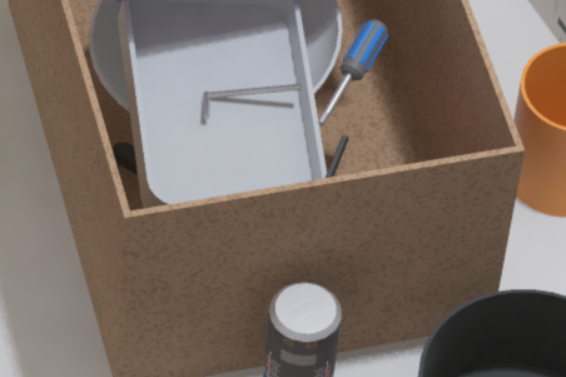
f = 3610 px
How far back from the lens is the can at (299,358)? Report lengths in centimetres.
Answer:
265
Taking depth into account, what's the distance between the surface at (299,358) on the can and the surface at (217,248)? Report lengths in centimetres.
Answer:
10
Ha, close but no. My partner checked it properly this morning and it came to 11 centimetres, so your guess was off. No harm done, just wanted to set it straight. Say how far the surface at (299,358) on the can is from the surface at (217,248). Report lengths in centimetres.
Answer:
11
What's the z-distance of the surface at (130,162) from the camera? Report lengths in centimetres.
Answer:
309
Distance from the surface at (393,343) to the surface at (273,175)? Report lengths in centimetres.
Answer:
19
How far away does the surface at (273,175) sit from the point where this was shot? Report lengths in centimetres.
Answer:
293
